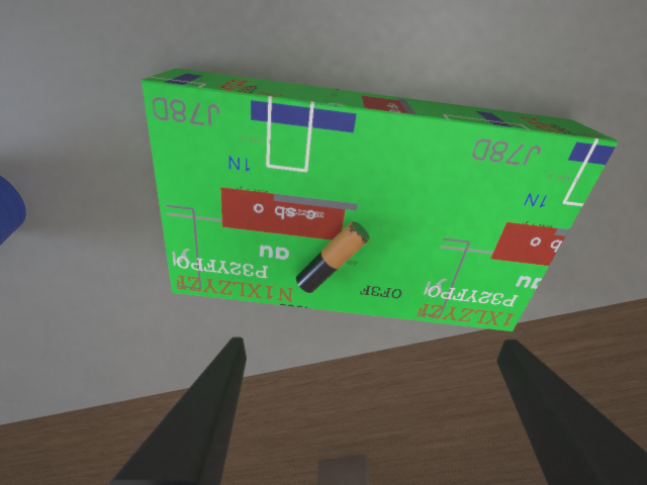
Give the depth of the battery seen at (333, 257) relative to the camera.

201 mm

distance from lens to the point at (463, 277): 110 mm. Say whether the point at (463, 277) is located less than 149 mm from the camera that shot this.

yes

